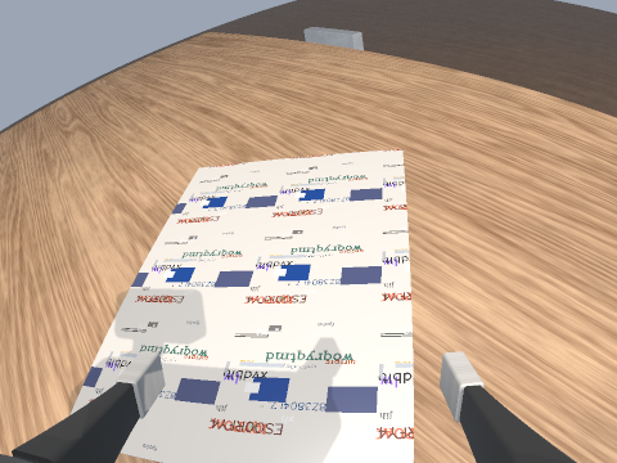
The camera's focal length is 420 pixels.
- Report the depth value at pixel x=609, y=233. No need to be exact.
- ~10 inches
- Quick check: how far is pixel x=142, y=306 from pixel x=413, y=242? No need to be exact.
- ~8 inches
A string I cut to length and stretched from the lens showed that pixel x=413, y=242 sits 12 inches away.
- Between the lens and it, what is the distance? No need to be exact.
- 12 inches
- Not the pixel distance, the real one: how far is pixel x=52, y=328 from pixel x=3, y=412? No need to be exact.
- ~3 inches
